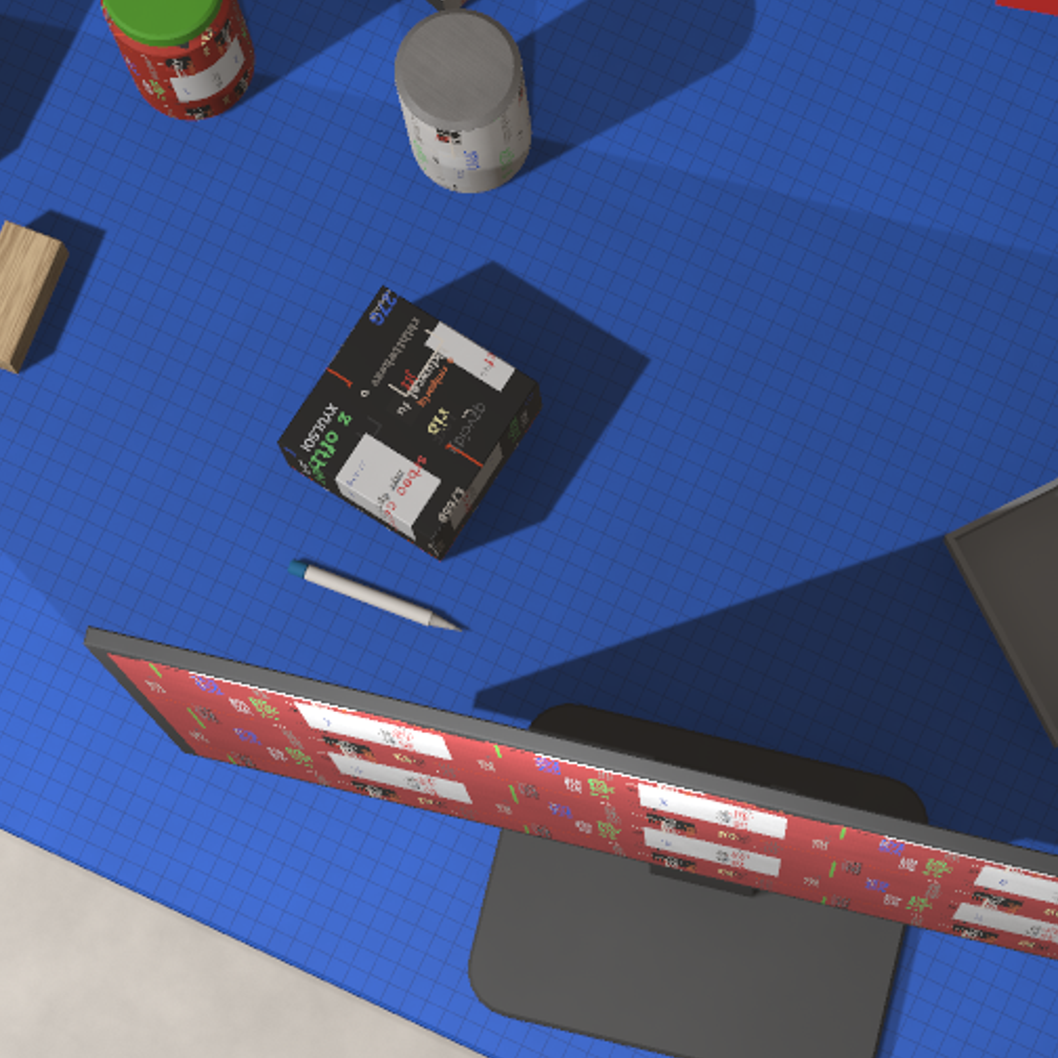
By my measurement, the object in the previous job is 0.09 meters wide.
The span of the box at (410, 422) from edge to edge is 0.11 meters.
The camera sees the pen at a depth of 2.11 meters.
